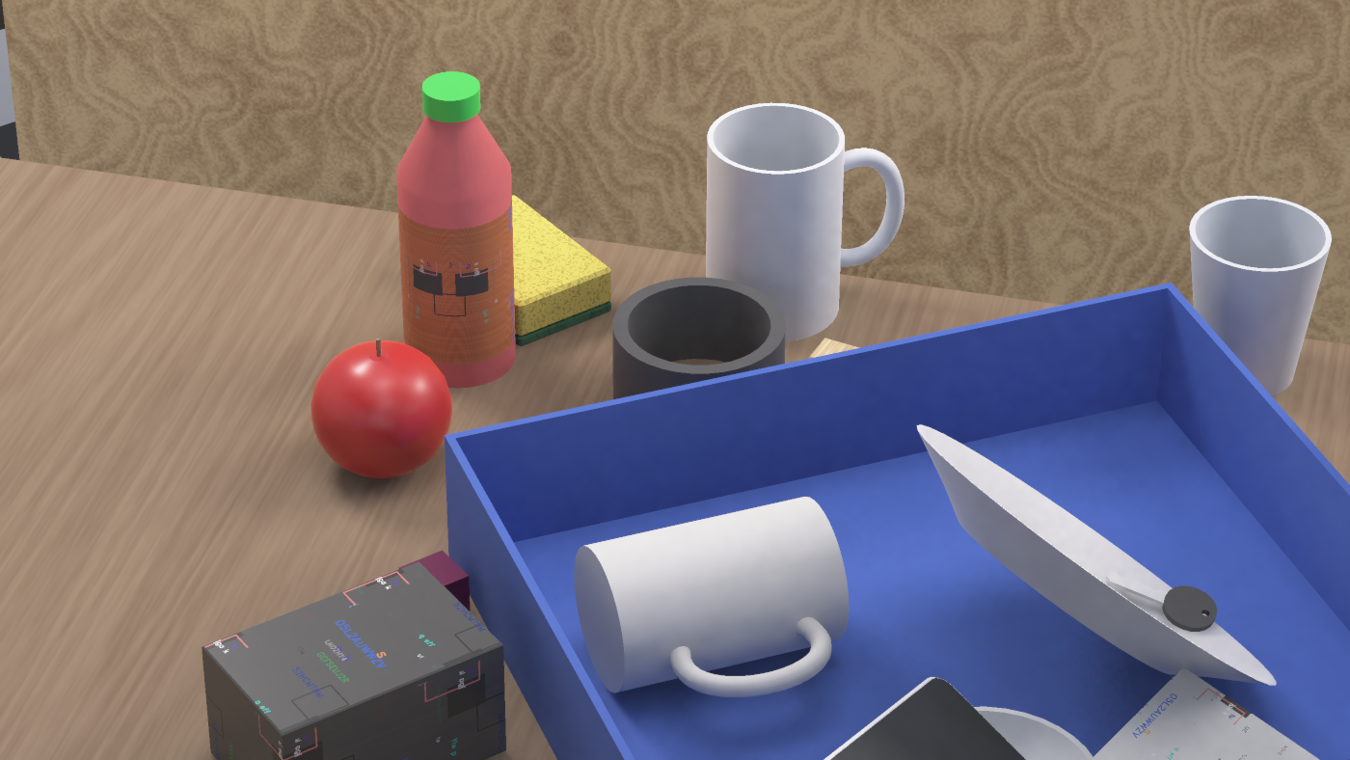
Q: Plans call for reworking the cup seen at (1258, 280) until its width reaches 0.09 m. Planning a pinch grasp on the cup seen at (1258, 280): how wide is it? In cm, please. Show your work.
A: Depth ≈ 196.4 cm
Opposite edges: (1192, 273), (1312, 307)
Apparent span = √((1312 − 1192)² + (307 − 273)²) = 125 px
Focal length ≈ 3720 px
Real span = depth × apparent span ÷ focal length = 196.4 × 125 ÷ 3720 = 6.6 cm
